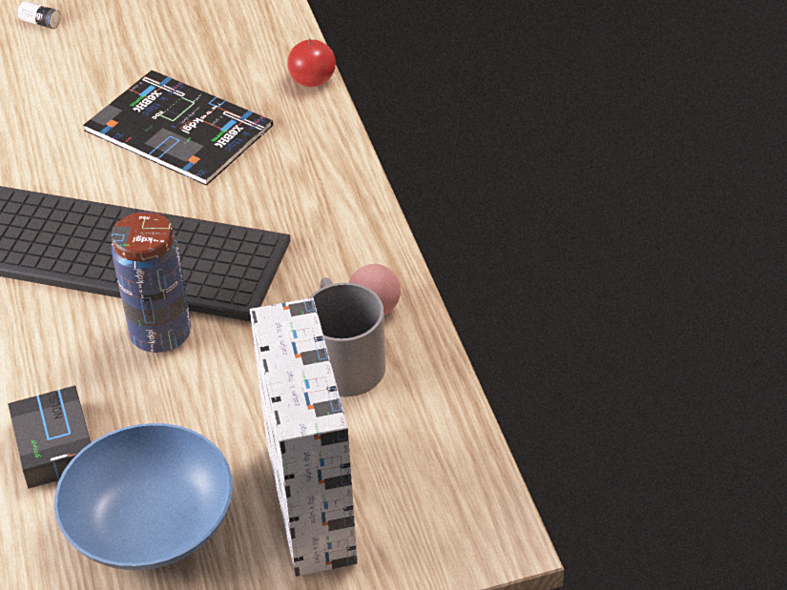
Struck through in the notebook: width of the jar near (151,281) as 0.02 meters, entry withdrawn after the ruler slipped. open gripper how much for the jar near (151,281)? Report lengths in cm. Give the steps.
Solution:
Depth ≈ 157.5 cm
Edge pixels: (119, 287), (182, 276)
Size in the image = sqrt((182 - 119)^2 + (287 - 276)^2) = 64 px
Focal length ≈ 1560 px
Physical size = depth * size in the image / focal length = 157.5 * 64 / 1560 = 6.5 cm
